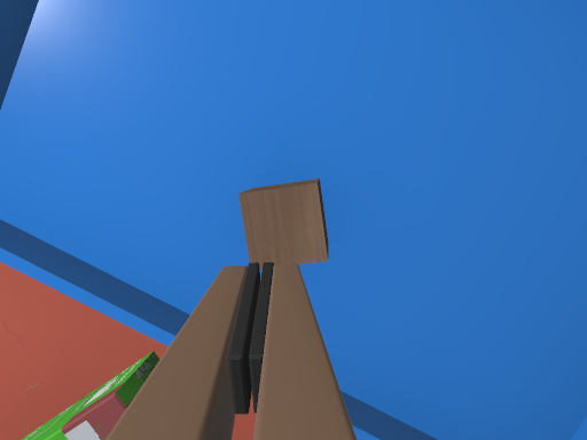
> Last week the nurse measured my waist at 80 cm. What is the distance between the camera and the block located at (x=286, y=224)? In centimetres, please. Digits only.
15.2
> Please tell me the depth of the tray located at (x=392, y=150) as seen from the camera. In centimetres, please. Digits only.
17.2
